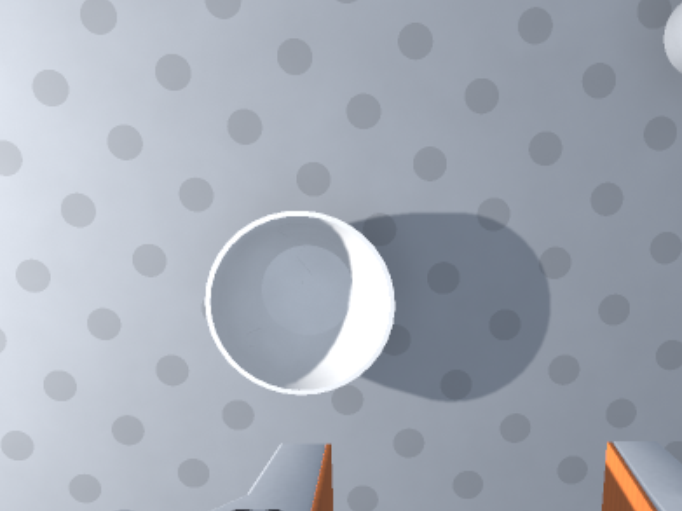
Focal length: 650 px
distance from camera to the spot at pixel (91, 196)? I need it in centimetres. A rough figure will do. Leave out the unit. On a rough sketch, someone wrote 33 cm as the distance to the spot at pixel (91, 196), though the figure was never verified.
43
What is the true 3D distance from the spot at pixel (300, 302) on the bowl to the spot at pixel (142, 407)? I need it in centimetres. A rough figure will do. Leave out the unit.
13
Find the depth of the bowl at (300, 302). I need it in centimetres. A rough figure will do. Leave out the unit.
43
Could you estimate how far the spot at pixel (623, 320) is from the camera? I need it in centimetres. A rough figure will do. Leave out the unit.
43
